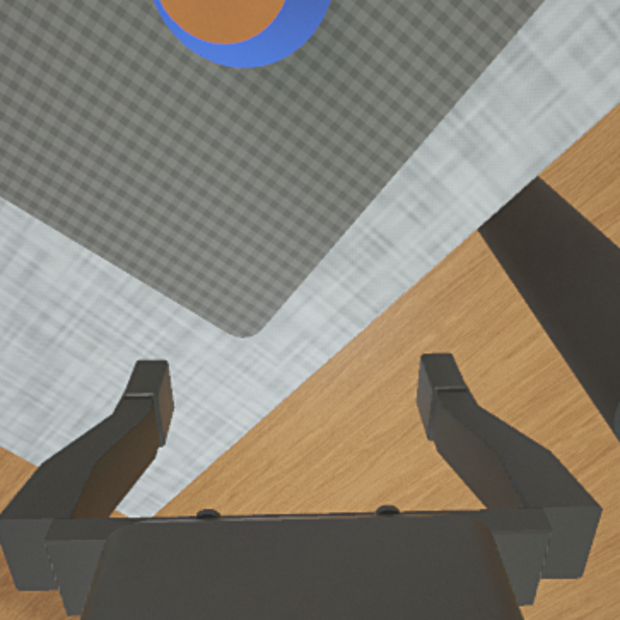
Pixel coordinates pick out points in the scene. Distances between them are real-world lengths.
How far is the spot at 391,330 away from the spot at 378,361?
8.4cm
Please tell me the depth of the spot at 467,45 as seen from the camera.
27.9cm
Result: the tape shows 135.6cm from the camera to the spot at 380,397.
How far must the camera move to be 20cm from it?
115.6cm
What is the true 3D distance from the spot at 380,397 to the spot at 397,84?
111.8cm
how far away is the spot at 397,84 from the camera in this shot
28.8cm
